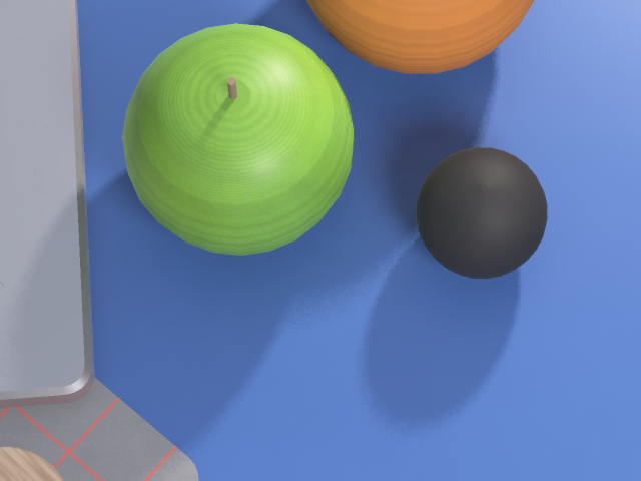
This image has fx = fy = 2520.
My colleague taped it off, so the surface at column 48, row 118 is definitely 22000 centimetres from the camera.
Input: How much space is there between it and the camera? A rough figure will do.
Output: Roughly 79 centimetres. The 22000 centimetres figure must have the wrong number or unit.
